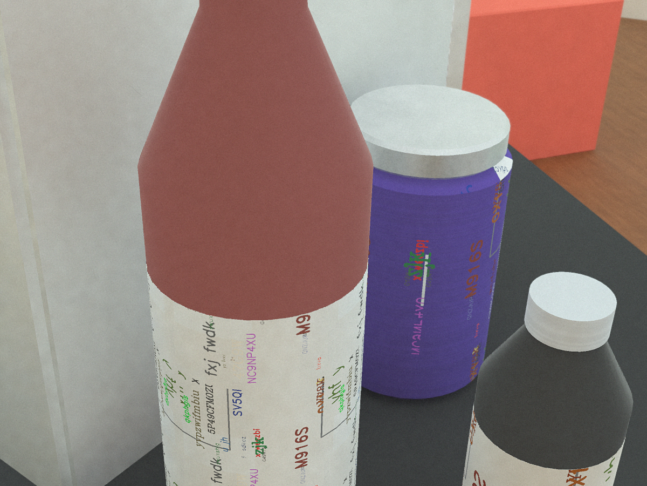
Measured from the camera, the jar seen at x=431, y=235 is 42.6 centimetres away.
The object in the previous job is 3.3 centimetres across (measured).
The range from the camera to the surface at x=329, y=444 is 33.2 centimetres.
